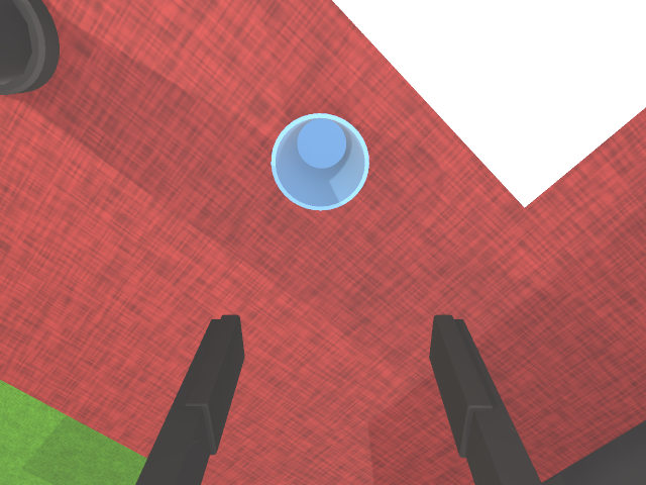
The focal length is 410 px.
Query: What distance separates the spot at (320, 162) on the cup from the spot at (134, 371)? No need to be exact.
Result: ~32 cm
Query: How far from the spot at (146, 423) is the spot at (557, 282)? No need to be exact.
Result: ~50 cm
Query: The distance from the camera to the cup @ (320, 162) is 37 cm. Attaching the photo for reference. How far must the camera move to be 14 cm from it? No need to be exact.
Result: 23 cm
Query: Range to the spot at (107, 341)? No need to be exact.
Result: ~46 cm
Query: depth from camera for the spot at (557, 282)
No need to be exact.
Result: ~42 cm
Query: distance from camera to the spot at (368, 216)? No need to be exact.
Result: ~40 cm
